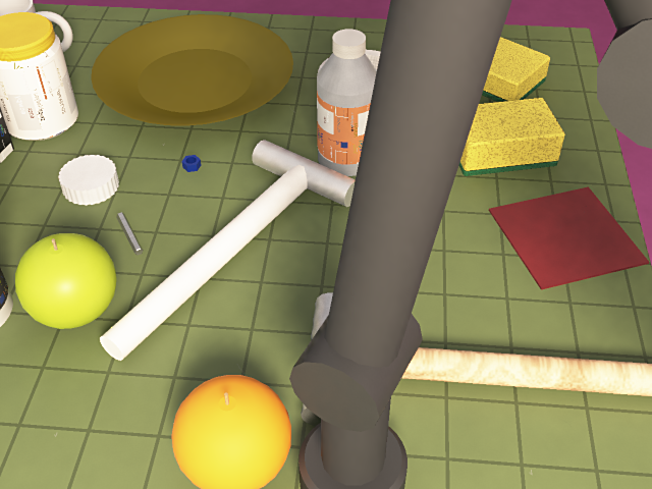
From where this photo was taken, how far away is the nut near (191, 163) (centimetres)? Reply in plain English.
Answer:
Relative to the camera, the nut near (191, 163) sits at a depth of 83 cm.
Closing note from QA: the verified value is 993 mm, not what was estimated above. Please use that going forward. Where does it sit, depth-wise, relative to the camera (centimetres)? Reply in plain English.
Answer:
Measured from the camera, the nut near (191, 163) is 99.3 cm away.
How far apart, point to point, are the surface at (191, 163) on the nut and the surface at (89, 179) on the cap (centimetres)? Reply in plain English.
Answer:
Measured point to point, the surface at (191, 163) on the nut and the surface at (89, 179) on the cap are 12.3 cm apart.
